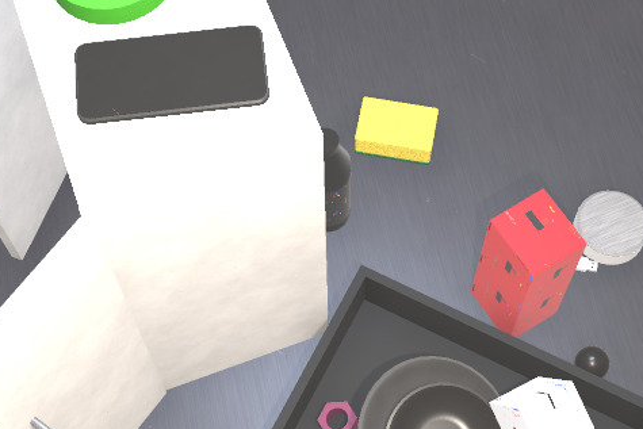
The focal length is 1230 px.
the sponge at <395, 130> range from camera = 149 cm
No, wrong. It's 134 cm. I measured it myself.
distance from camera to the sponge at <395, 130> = 134 cm
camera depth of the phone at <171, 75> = 92 cm
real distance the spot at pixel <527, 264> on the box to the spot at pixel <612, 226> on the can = 22 cm
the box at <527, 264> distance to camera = 111 cm
